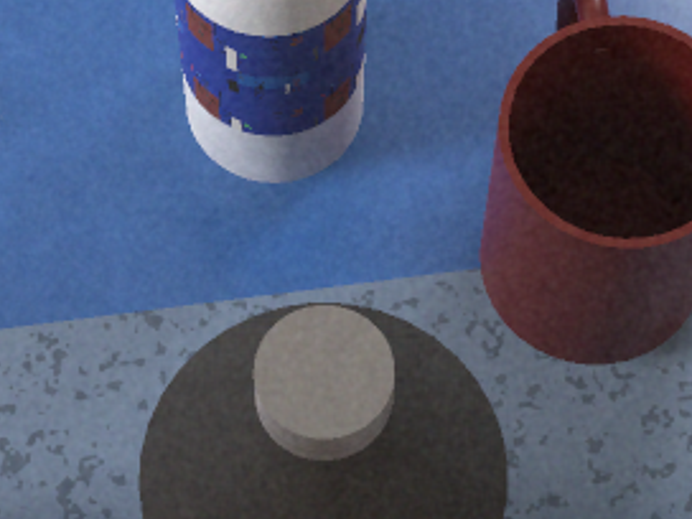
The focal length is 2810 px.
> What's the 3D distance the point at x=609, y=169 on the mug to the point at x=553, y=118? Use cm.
4.7 cm.
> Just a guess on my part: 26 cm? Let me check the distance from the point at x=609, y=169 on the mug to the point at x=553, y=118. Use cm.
4.7 cm.
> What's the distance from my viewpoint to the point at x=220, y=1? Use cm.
82.8 cm.
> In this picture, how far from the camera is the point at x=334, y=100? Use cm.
90.5 cm.
